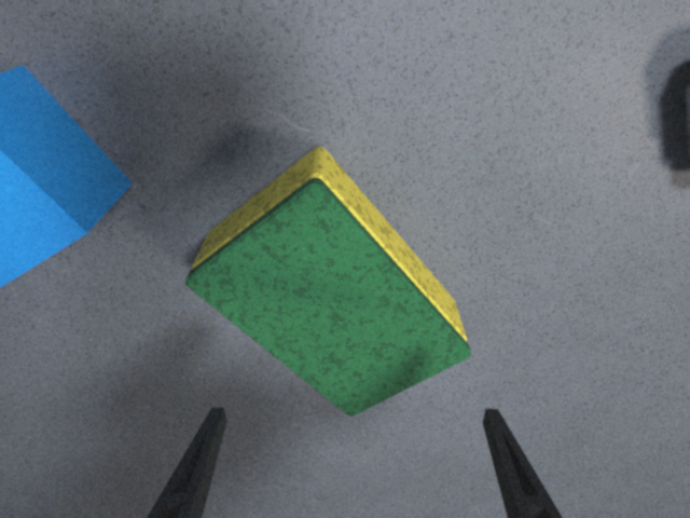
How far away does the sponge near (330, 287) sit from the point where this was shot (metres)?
0.146
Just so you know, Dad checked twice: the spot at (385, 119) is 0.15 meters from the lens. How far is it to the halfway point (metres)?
0.075
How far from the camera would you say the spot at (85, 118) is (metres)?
0.15
